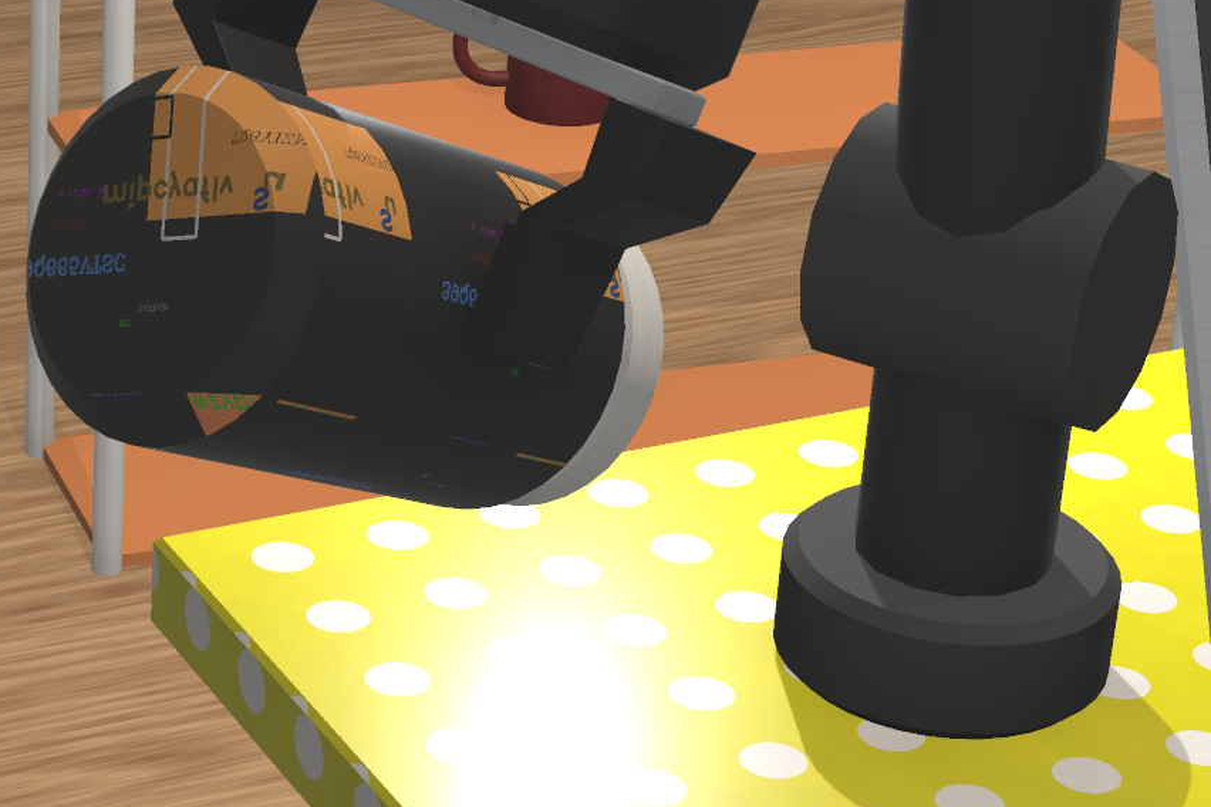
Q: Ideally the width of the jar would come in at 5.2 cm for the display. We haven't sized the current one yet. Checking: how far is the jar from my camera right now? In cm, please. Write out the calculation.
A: True size ≈ 6.6 cm
Edge pixels: (296, 477), (394, 125)
Size in the image = sqrt((394 - 296)^2 + (477 - 125)^2) = 365 px
Focal length ≈ 3820 px
Distance = focal length * true size / size in the image = 3820 * 6.6 / 365 = 69.1 cm
